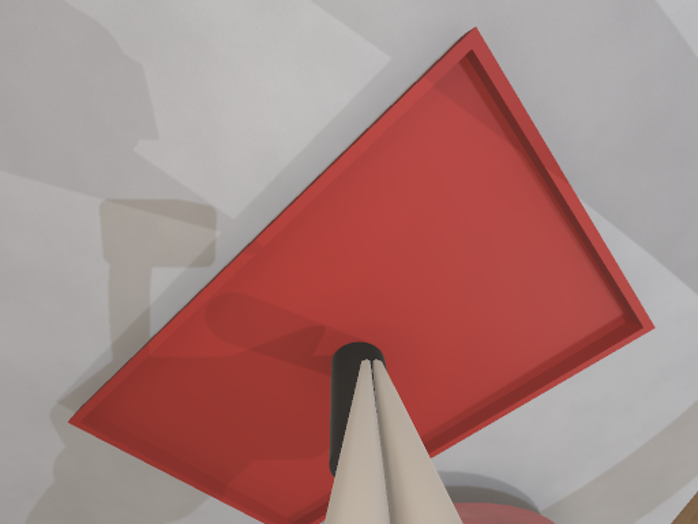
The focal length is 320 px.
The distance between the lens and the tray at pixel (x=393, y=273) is 163mm.
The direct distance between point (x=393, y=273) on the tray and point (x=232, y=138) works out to 98mm.
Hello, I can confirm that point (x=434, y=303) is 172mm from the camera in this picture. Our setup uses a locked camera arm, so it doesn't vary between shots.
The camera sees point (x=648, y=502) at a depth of 265mm.
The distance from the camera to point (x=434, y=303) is 172mm.
